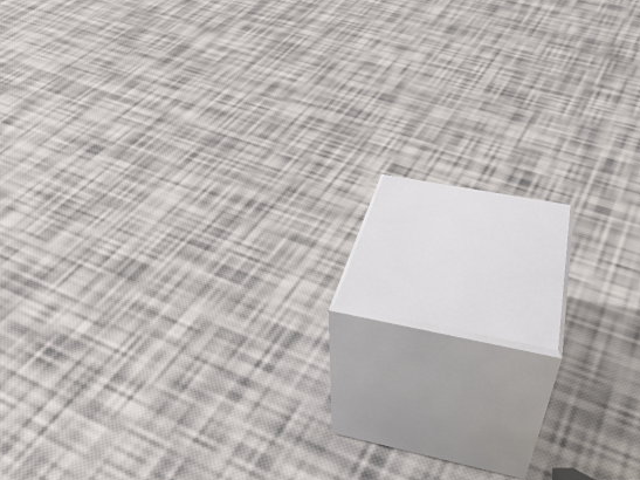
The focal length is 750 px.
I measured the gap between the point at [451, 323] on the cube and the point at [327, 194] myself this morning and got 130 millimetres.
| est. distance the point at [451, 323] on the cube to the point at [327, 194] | 130 millimetres |
